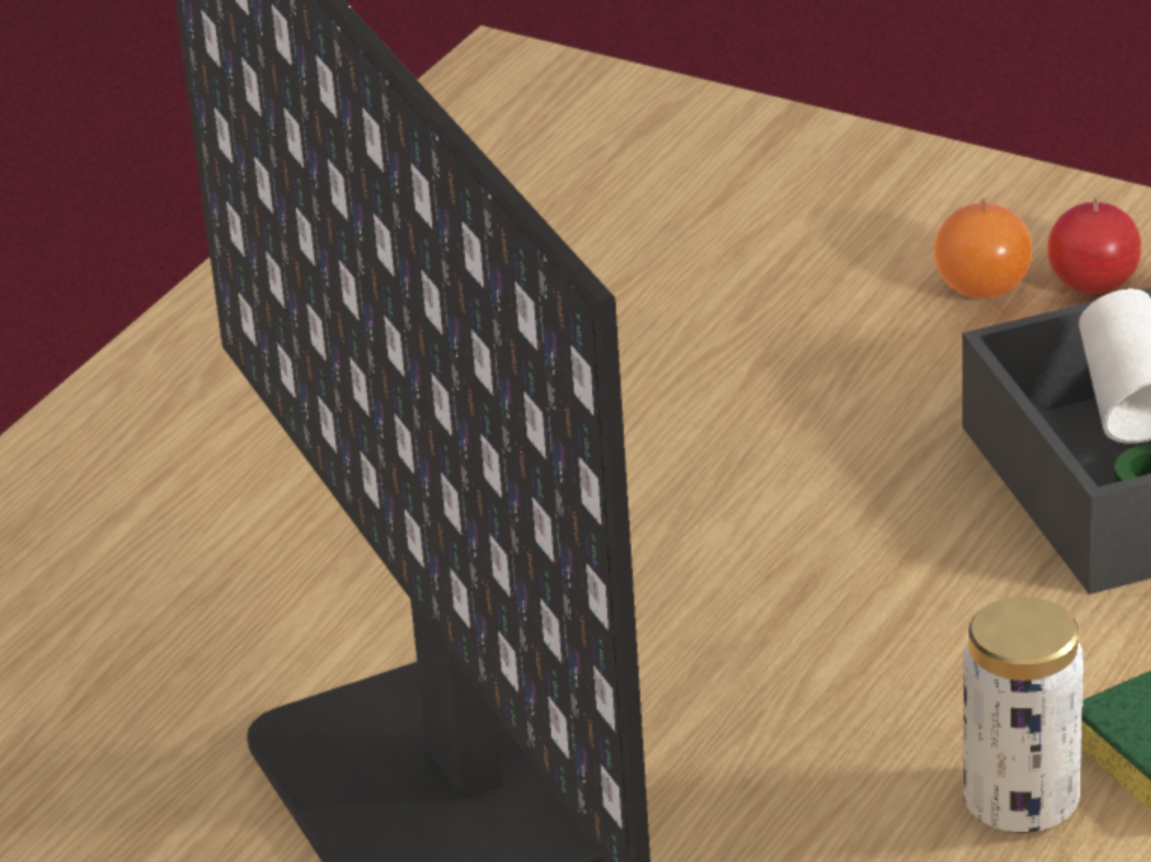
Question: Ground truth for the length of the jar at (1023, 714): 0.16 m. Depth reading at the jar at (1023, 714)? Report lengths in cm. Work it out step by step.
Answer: Actual size ≈ 16.0 cm, as given
Endpoints: (1023, 597), (1023, 832)
Size in pixels = 832 - 597 = 235 px
Focal length ≈ 3970 px
Distance = focal length · actual size / size in pixels = 3970 · 16.0 / 235 = 270.3 cm
